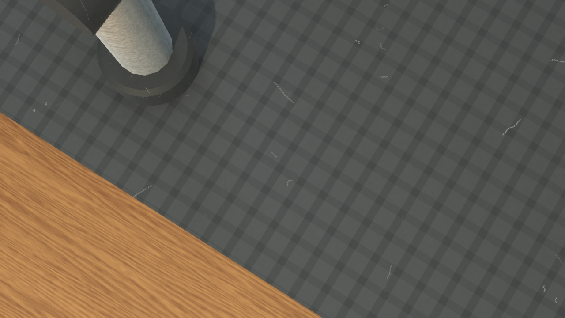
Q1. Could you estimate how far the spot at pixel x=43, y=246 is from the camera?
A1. 116.2cm

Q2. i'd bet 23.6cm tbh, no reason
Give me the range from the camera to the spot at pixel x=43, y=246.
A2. 116.2cm

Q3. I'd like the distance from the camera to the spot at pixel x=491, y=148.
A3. 54.8cm

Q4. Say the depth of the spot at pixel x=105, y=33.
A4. 44cm

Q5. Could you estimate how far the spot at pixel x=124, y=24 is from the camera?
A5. 43cm

